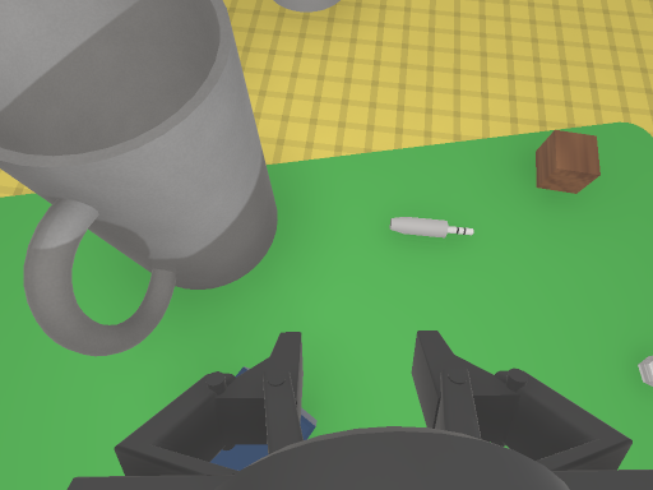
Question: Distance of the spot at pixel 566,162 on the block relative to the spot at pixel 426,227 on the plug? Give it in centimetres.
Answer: 7.8 centimeters

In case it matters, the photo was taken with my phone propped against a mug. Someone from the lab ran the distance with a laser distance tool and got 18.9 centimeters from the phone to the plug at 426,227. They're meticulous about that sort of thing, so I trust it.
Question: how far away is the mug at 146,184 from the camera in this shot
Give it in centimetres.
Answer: 9.7 centimeters

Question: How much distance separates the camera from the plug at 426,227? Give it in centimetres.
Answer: 18.9 centimeters

